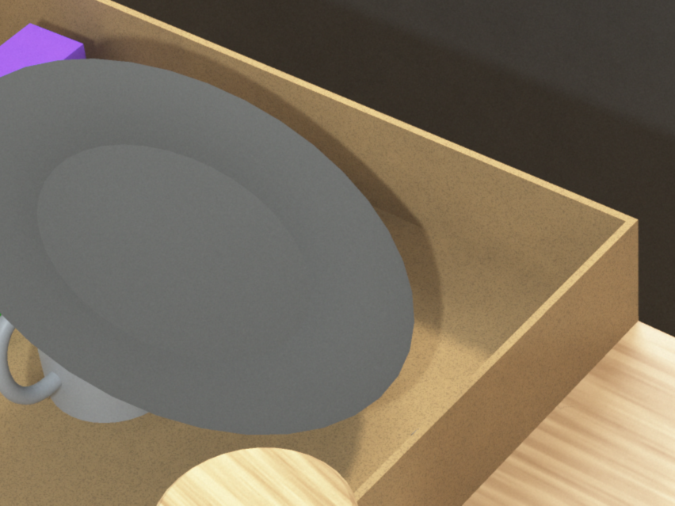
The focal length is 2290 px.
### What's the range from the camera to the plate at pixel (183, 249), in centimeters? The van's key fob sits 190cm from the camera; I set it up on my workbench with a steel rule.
121cm

